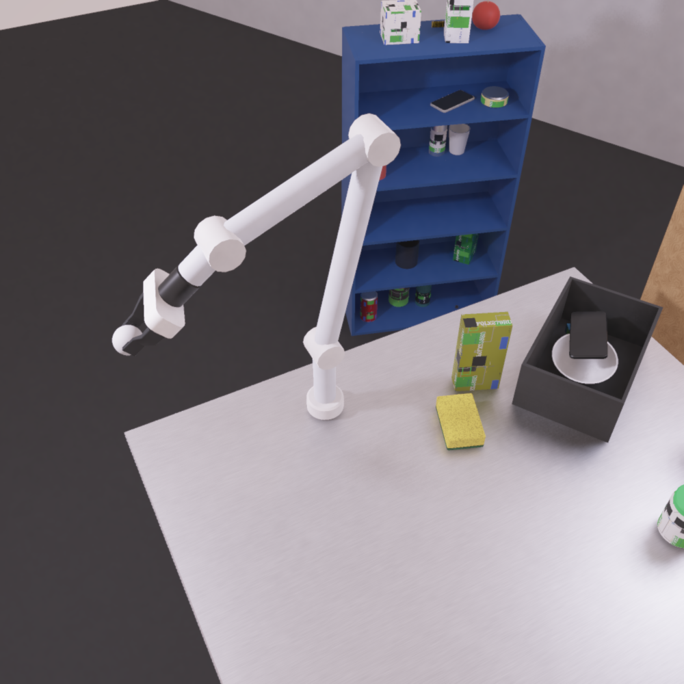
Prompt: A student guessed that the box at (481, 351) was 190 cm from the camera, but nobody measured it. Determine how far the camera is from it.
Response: Depth: 151.1 cm.

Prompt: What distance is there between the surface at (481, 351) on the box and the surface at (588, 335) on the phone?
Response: It's about 24.3 cm.

